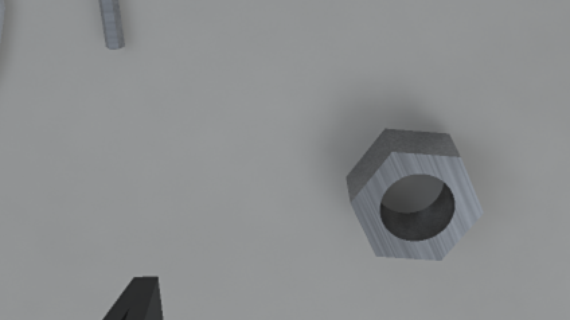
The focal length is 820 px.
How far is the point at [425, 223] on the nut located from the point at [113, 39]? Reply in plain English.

About 10cm, straight-line.

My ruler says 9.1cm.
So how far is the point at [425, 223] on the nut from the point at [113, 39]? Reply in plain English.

The answer is 9.1cm.

